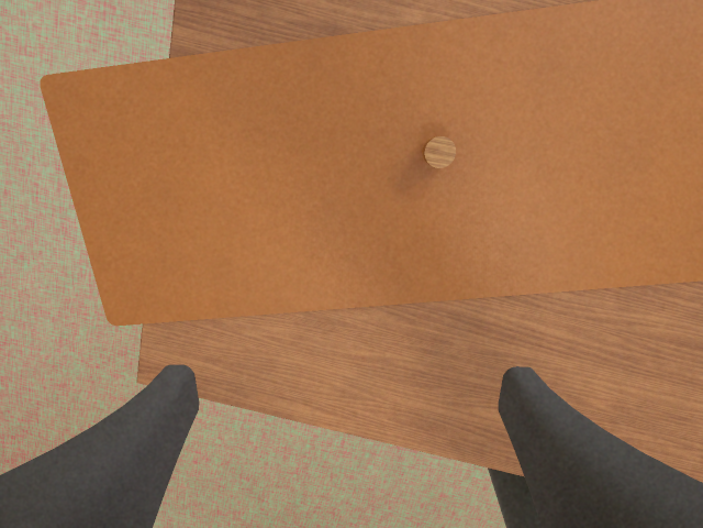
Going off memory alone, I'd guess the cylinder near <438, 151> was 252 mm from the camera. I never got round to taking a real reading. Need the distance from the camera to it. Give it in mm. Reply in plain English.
The depth of the cylinder near <438, 151> is 351 mm.
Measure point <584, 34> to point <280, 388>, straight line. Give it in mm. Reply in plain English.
As the crow flies, point <584, 34> to point <280, 388> is 413 mm.
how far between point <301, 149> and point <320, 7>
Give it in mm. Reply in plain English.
Going straight from point <301, 149> to point <320, 7> covers 111 mm.
